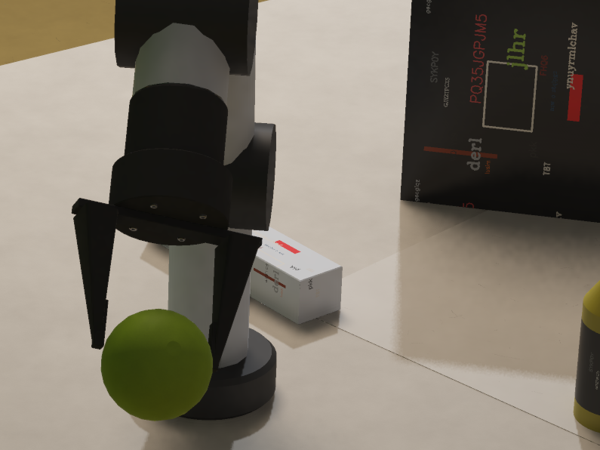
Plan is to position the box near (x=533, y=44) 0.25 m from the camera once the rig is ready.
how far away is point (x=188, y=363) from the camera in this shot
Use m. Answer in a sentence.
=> I'd say 1.84 m.
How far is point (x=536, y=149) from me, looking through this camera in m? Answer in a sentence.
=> Its depth is about 2.56 m.
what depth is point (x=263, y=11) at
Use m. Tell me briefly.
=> About 3.02 m from the camera.
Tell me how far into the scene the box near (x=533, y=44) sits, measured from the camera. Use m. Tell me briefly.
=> 2.52 m, roughly.
